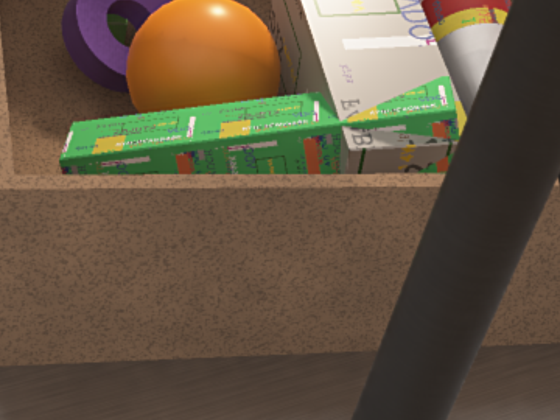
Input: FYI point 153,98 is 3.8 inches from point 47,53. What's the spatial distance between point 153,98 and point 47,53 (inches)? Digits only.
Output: 3.8
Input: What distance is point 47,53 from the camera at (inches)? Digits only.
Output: 29.6
